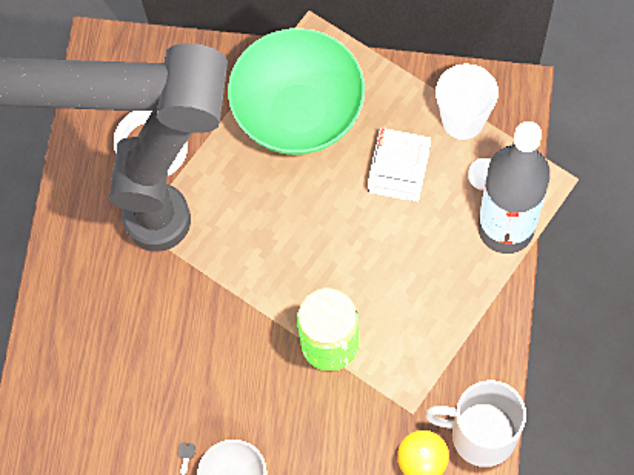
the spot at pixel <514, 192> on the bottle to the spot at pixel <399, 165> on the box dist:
0.24 m
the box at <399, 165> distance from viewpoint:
1.95 m
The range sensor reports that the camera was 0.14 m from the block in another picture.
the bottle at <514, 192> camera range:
1.75 m
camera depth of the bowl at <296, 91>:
2.02 m
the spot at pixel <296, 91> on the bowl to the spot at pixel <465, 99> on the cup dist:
0.23 m
